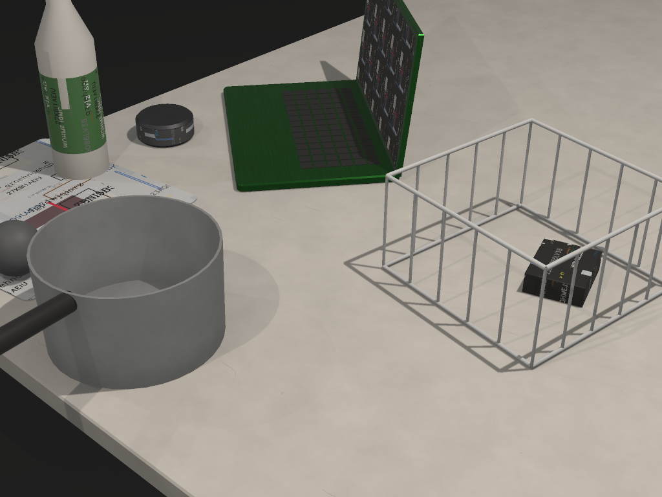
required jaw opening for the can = 3.2 inches
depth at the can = 57.5 inches
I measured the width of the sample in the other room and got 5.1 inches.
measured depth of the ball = 45.4 inches
